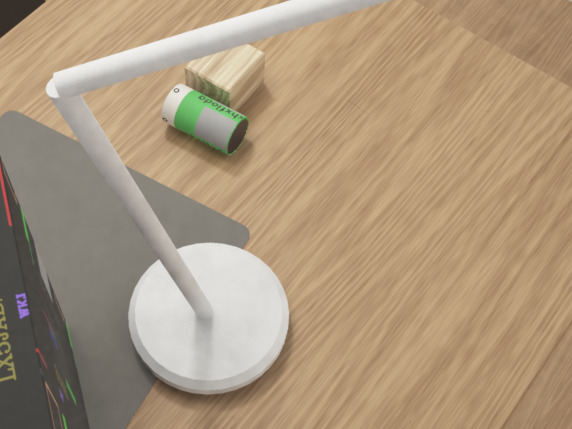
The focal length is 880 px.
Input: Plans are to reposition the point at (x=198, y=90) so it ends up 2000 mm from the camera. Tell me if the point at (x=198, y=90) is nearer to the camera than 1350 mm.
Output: Yes
